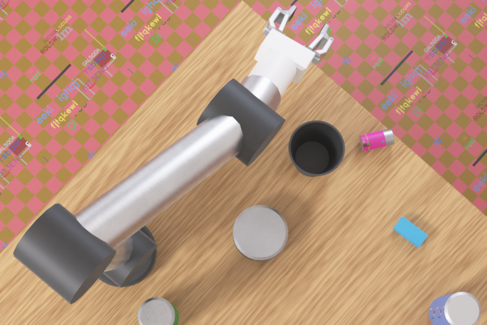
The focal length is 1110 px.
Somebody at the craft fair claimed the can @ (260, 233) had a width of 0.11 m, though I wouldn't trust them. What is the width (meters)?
0.08 m

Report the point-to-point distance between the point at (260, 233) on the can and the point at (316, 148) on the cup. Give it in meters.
0.17 m

